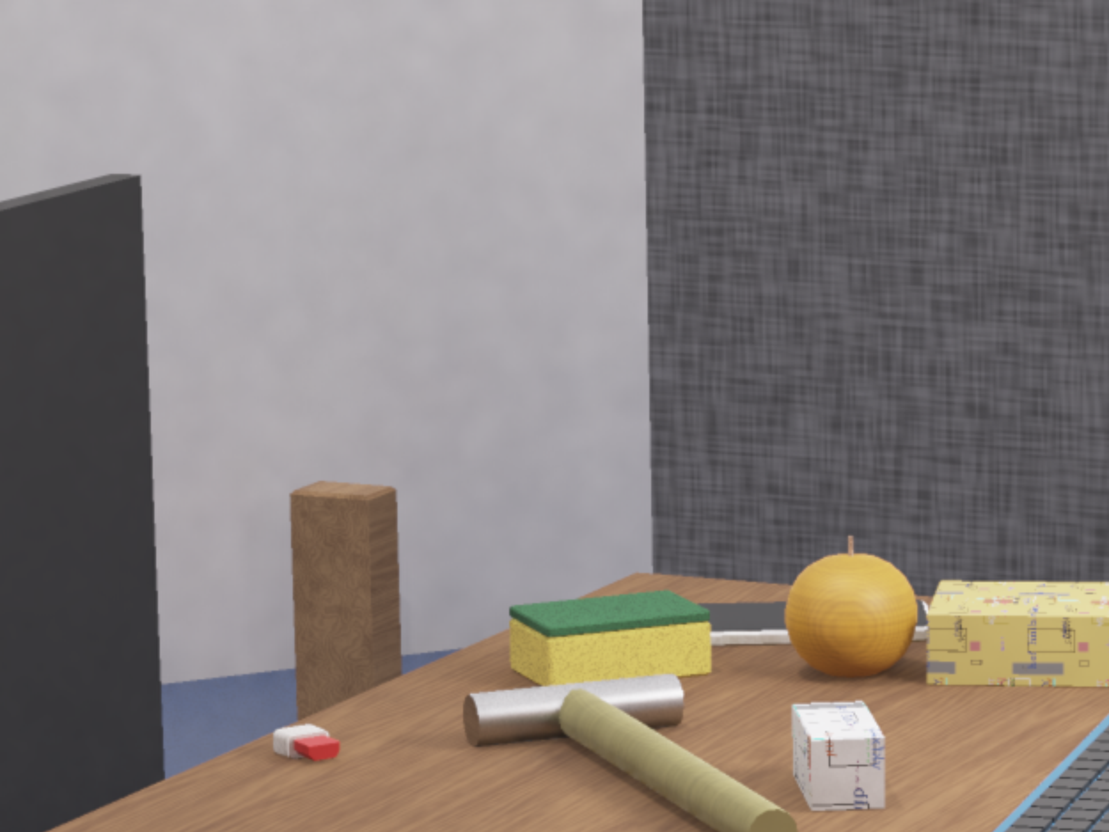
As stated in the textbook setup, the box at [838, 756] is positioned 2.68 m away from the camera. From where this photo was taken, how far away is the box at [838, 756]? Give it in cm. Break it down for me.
Distance from the camera ≈ 268.0 cm (given)
No estimate is needed, so the answer is 268.0 cm.
